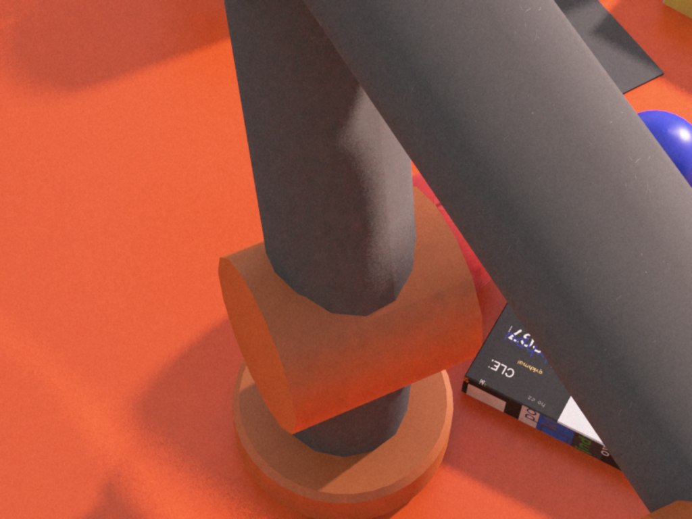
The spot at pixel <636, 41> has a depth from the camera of 1.093 m.
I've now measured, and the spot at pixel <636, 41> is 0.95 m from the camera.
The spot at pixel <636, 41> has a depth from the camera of 0.95 m.
